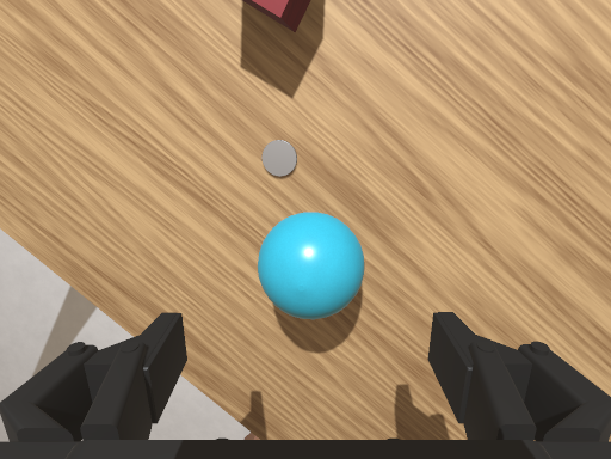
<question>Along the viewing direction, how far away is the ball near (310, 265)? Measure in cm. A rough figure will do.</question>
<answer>17cm.</answer>
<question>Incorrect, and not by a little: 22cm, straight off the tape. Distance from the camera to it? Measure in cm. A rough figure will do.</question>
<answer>22cm.</answer>
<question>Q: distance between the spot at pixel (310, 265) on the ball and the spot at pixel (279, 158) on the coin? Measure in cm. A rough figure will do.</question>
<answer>9cm.</answer>
